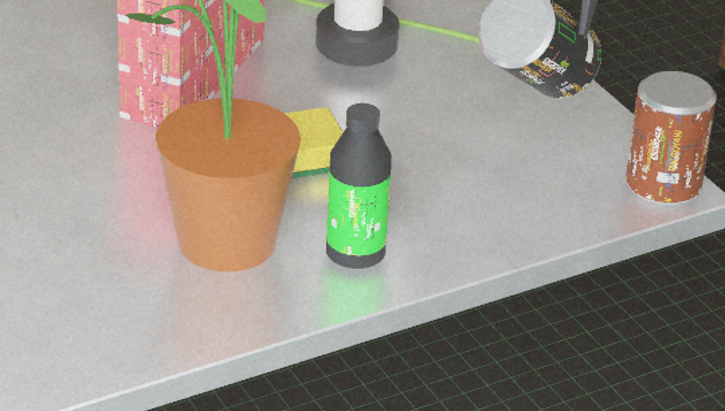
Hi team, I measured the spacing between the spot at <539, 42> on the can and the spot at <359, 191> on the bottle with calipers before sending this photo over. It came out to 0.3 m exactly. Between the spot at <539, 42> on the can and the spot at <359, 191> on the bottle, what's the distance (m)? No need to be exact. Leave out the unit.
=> 0.3
